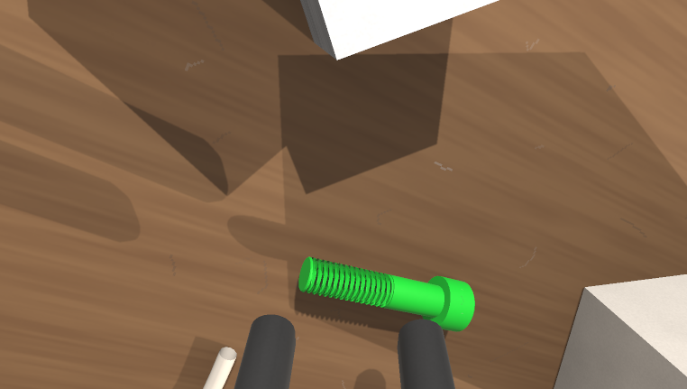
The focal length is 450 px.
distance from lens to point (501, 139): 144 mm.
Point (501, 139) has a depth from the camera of 144 mm.
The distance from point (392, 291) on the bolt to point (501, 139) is 60 mm.
